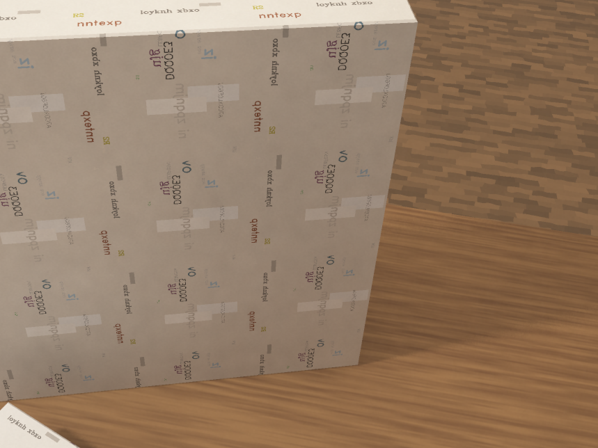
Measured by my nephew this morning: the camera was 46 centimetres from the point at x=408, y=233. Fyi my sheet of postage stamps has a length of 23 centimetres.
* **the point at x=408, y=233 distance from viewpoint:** 46 centimetres
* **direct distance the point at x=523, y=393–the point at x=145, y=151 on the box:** 21 centimetres
